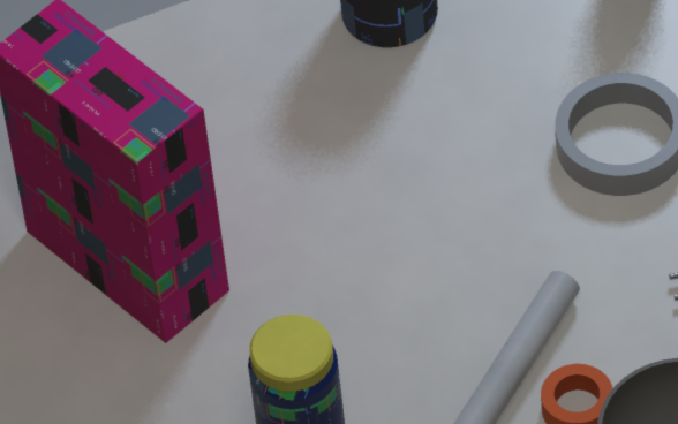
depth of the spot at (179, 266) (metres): 3.45
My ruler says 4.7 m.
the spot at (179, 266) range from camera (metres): 4.7
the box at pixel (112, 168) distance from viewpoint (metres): 4.59
